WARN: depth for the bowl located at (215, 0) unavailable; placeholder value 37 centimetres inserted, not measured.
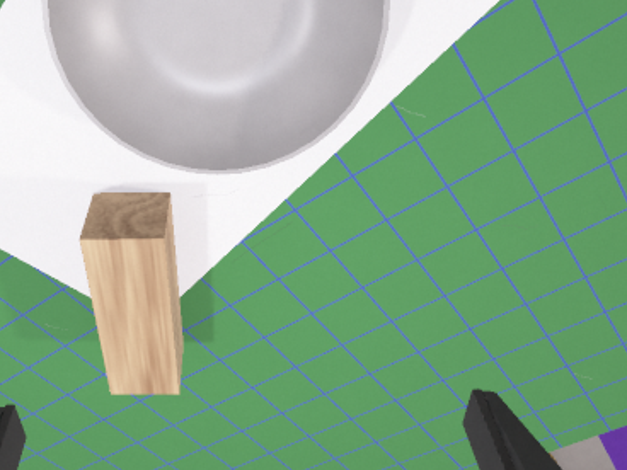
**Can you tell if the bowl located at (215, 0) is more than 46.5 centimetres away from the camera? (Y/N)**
N

